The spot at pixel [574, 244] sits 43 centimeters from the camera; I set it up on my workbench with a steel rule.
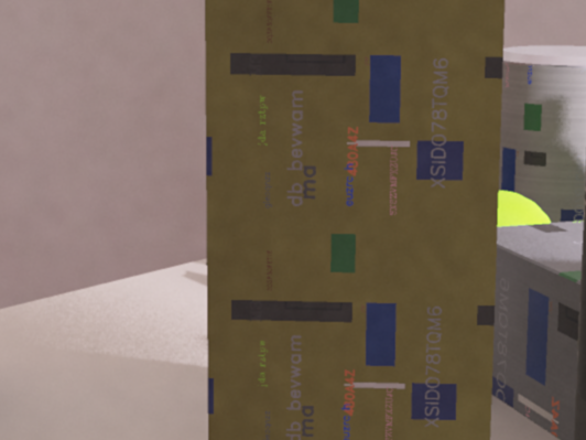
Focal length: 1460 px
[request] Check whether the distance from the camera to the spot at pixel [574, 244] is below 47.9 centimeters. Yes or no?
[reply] Yes
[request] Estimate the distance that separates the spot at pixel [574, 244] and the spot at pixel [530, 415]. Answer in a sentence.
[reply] It comes to 5.3 centimeters.
